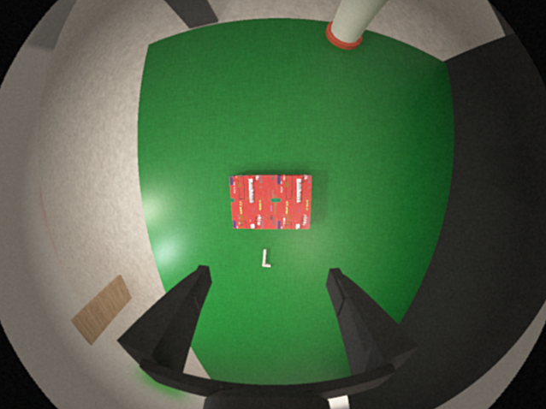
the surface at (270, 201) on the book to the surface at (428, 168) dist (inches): 17.4
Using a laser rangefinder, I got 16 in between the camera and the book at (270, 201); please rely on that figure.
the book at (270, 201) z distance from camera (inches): 16
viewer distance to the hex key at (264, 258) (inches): 18.3
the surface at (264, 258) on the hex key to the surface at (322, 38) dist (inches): 23.1
